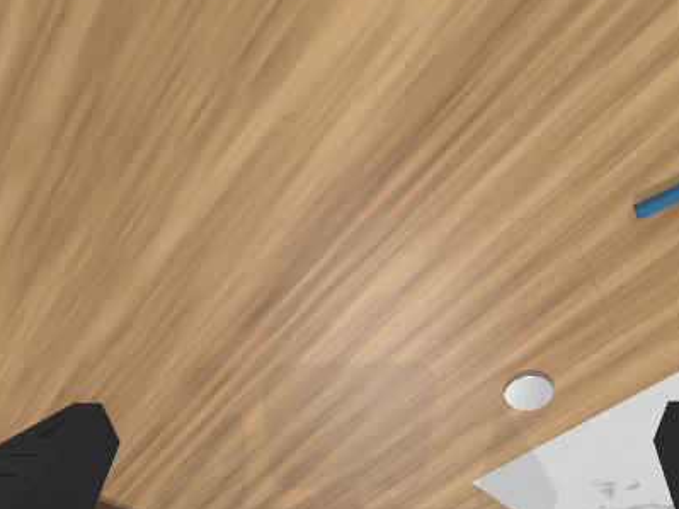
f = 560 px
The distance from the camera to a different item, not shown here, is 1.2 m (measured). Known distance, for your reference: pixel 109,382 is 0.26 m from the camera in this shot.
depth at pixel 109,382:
0.26 m
